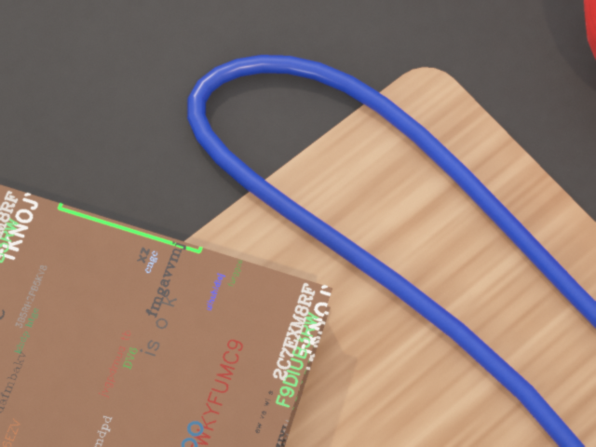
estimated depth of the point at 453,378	0.348 meters
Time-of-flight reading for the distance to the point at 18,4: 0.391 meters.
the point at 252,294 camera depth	0.337 meters
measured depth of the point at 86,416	0.325 meters
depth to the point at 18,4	0.391 meters
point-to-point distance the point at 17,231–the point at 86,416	0.056 meters
